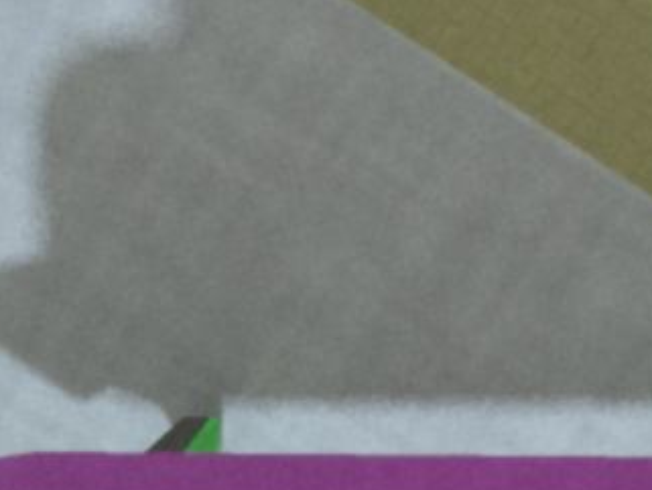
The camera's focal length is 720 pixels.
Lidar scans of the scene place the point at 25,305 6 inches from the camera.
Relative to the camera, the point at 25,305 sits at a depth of 6 inches.
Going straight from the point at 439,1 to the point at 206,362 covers 28 inches.
